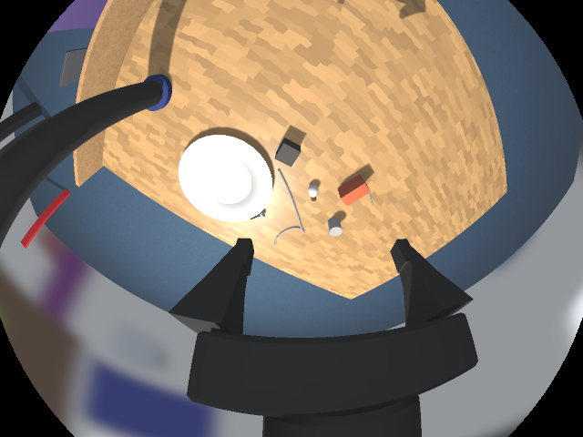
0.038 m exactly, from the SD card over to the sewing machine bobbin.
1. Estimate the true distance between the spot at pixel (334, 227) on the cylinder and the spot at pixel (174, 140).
Just about 0.479 m.
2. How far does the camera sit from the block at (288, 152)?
I'd say 0.376 m.
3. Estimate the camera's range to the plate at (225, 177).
Estimated at 0.457 m.
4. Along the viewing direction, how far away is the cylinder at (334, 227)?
Roughly 0.511 m.
